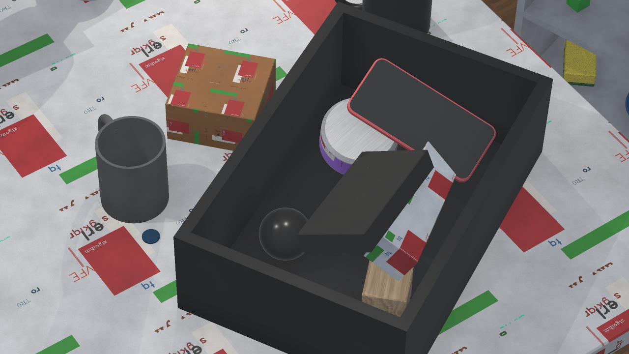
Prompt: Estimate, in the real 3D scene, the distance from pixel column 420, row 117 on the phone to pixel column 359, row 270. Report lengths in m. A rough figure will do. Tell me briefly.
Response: 0.2m

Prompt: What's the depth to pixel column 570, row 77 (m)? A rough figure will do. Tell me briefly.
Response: 3.6m.

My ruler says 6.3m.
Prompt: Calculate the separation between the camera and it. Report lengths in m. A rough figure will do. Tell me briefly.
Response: 6.3m, as you mentioned.

